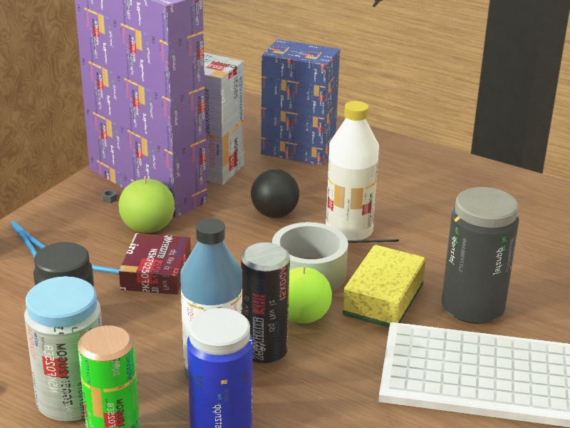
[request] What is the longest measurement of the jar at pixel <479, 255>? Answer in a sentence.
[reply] The span of the jar at pixel <479, 255> along its longest direction is 0.16 m.
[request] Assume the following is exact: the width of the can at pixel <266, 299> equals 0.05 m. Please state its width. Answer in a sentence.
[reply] The physical width of the can at pixel <266, 299> comes out to 0.05 m.
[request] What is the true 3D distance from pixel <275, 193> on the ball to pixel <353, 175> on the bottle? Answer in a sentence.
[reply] The 3D distance between pixel <275, 193> on the ball and pixel <353, 175> on the bottle comes to 0.12 m.
